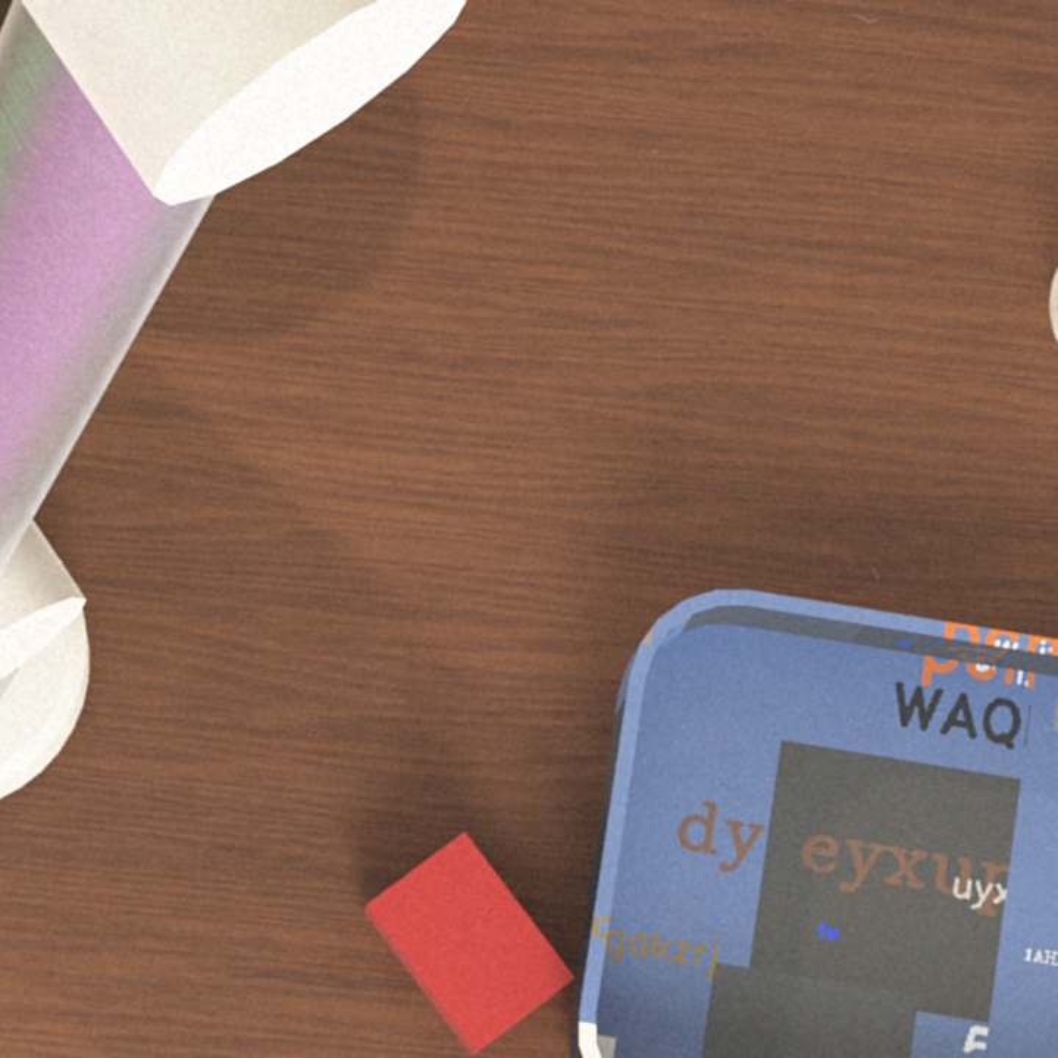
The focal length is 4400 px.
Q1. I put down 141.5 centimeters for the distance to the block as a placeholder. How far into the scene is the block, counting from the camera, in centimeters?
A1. Its depth is about 116.5 centimeters.

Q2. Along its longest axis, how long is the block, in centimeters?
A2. That's around 4.7 centimeters.

